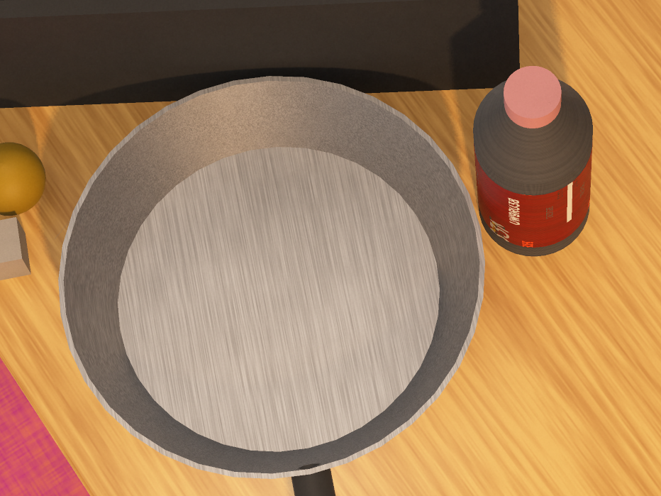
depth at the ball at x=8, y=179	1.4 m
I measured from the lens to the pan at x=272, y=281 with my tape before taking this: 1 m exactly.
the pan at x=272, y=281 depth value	1 m
